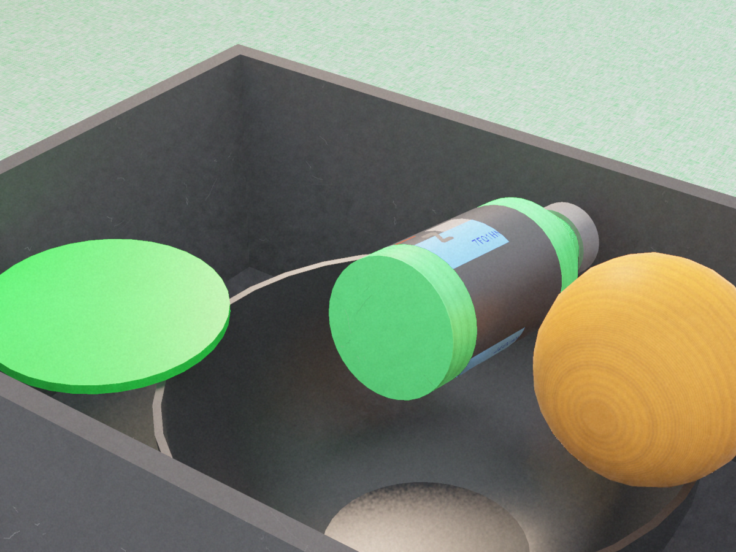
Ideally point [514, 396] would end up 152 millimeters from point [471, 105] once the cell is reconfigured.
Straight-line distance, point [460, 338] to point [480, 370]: 132 millimeters.
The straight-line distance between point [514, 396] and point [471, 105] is 2114 millimeters.
